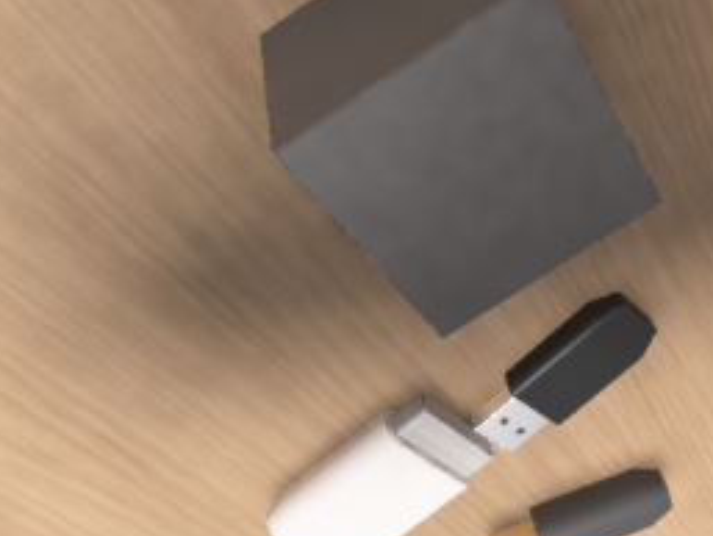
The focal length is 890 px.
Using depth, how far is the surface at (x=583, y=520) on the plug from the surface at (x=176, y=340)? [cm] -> ~9.8 centimeters
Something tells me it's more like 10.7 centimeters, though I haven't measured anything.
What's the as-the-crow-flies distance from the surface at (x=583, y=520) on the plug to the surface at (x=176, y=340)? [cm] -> About 9.8 centimeters apart.
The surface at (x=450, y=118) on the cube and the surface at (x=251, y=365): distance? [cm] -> That's roughly 8.1 centimeters.
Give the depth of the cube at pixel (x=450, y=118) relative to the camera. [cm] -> Roughly 10.7 centimeters from the viewpoint.
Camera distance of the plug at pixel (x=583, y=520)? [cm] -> 19.6 centimeters.
